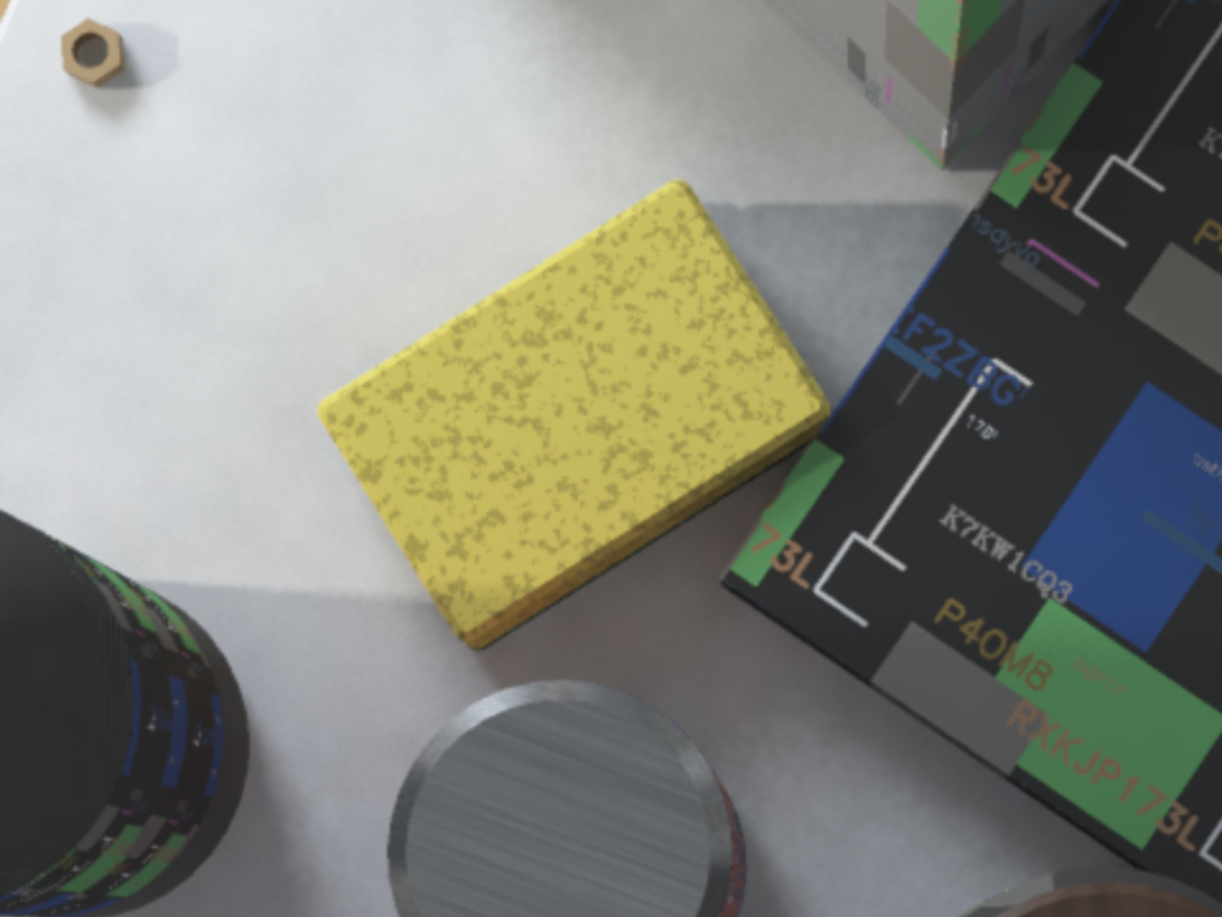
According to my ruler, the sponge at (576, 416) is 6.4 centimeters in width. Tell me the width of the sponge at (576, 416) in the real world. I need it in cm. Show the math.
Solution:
Real size = 6.4 cm (your figure)
Answer: 6.4 cm
